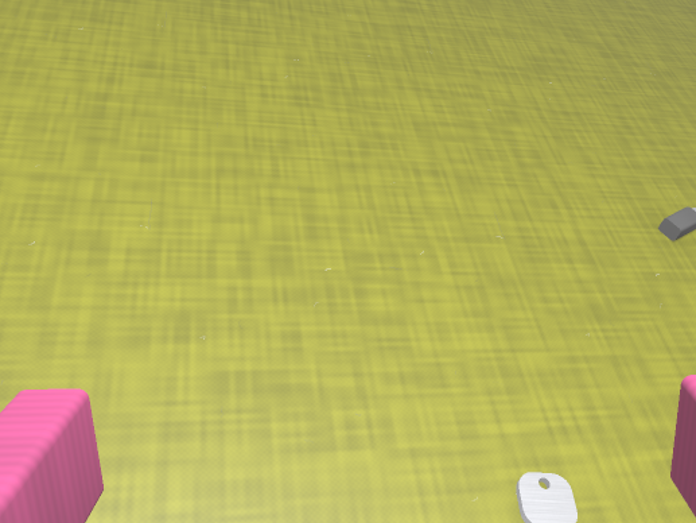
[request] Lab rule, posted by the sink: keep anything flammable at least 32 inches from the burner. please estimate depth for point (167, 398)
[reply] 9.5 inches
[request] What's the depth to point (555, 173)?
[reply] 14.4 inches
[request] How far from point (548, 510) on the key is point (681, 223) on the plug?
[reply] 6.9 inches
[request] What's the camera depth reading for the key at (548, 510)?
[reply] 9.2 inches
